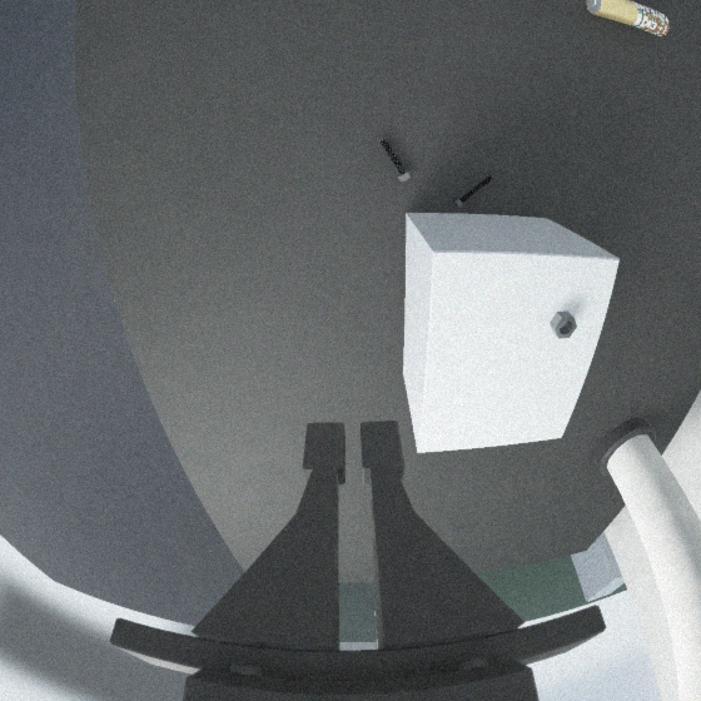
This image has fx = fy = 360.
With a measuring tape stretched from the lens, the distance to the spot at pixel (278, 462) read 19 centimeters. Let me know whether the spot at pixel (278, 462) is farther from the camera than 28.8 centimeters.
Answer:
no
